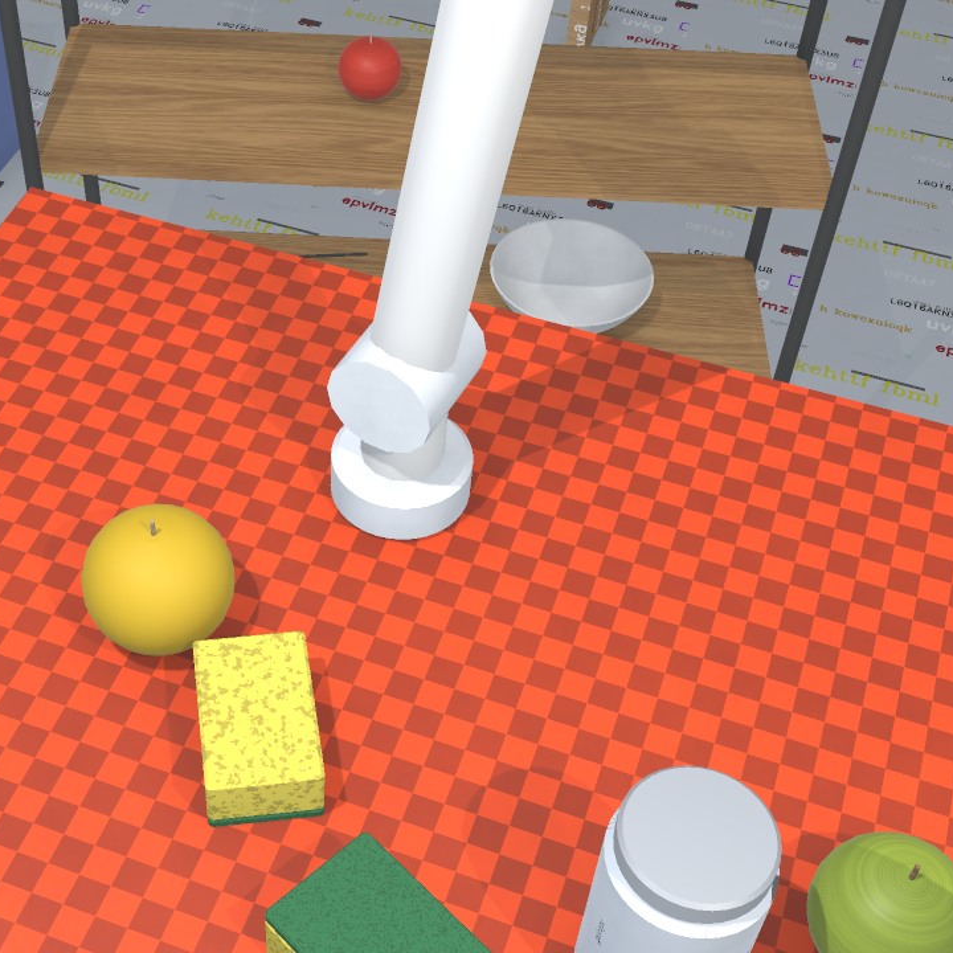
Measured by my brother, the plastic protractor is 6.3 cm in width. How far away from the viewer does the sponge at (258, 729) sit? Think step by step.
True span ≈ 5.8 cm
Edges: (201, 734), (317, 723)
Span in pixels = √((317 - 201)² + (734 - 723)²) = 117 px
Focal length ≈ 1650 px
Distance from the camera = focal length · true span / span in pixels = 1650 · 5.8 / 117 = 81.8 cm
